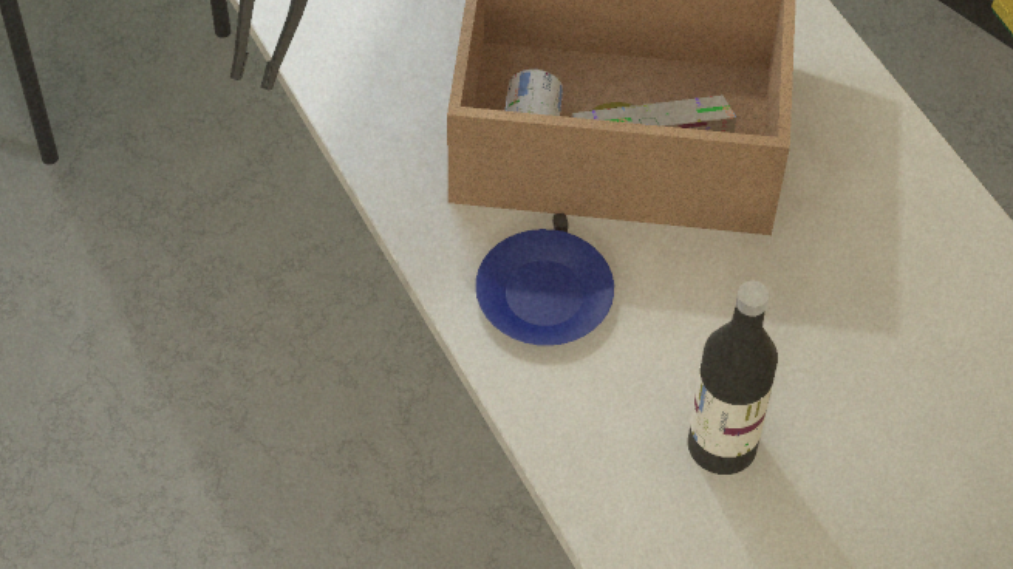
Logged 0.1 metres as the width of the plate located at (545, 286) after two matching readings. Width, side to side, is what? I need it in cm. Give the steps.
Physical size ≈ 10.0 cm (your figure)
Answer: 10.0 cm
